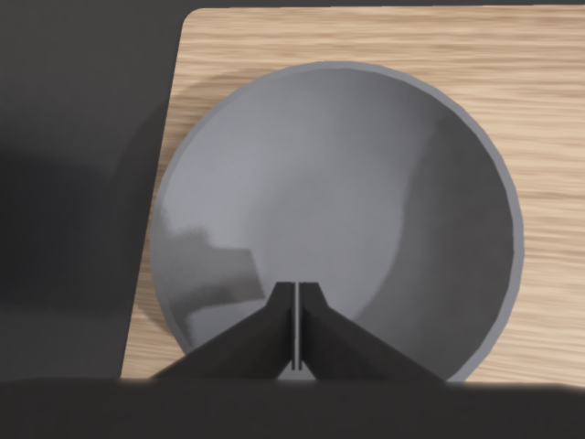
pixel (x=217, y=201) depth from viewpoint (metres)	0.155
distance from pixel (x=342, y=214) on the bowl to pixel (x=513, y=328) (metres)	0.074
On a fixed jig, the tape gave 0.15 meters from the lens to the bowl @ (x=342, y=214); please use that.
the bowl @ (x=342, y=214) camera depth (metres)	0.15
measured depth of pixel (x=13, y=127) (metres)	0.186
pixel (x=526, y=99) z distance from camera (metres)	0.153
